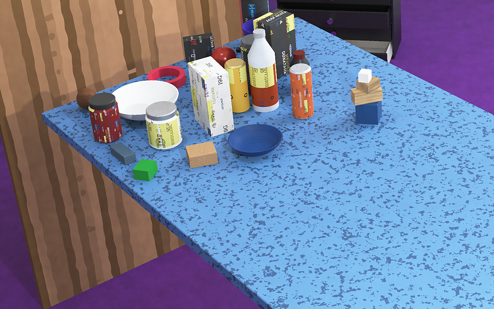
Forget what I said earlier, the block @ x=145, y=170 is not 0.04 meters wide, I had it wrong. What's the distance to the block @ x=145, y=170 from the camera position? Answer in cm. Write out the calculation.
True size ≈ 5.5 cm
Edges: (133, 168), (156, 171)
Size in pixels = √((156 − 133)² + (171 − 168)²) = 23 px
Focal length ≈ 1110 px
Depth = focal length × true size / size in pixels = 1110 × 5.5 / 23 = 265.4 cm
